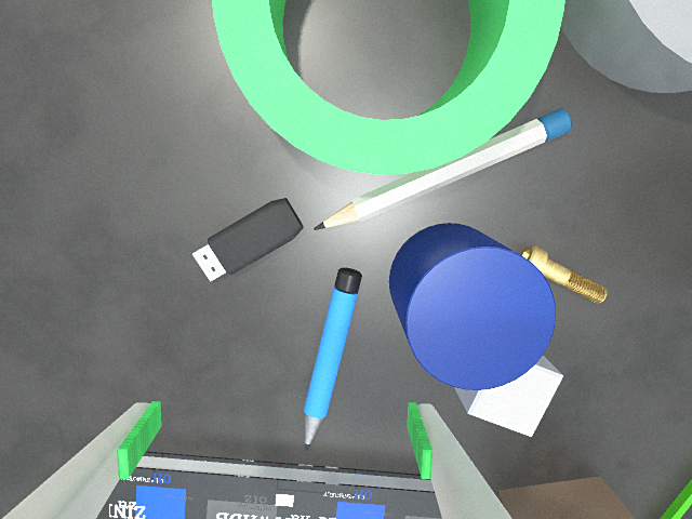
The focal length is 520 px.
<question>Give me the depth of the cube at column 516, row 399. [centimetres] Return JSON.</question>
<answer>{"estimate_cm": 21.4}</answer>
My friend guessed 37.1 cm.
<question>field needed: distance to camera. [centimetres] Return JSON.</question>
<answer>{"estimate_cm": 21.4}</answer>
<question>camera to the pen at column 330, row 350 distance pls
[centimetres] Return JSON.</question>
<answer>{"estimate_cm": 22.8}</answer>
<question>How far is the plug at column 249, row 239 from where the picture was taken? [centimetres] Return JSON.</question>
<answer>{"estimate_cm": 21.7}</answer>
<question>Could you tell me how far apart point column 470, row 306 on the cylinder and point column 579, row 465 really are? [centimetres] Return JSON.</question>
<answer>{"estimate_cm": 13.5}</answer>
